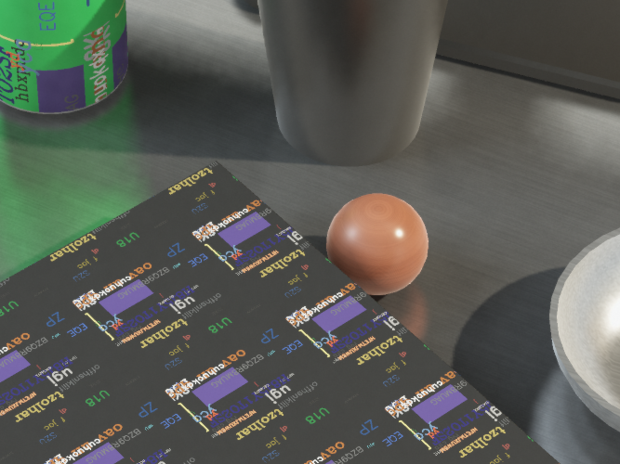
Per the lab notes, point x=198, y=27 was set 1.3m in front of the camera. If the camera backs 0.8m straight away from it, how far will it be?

2.1m

